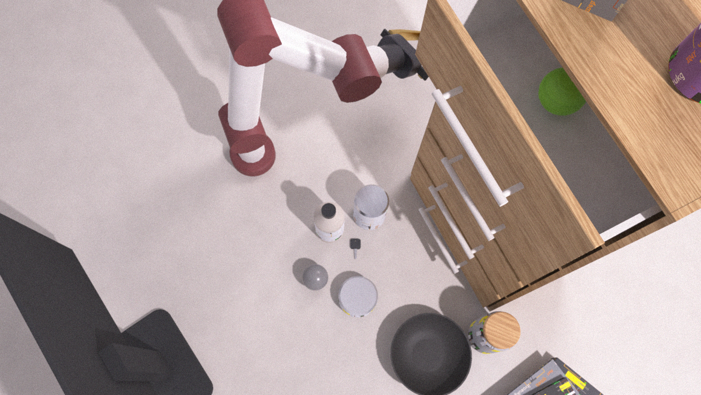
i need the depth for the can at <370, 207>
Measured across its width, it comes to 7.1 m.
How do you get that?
7.1 m can't be right, so I'll go by the picture.
True span: about 7.1 cm
Edges: (354, 205), (387, 208)
Span in the image = sqrt((387 - 354)^2 + (208 - 205)^2) = 33 px
Focal length: about 570 px
Depth = focal length * true span / span in the image = 570 * 7.1 / 33 = 122.6 cm
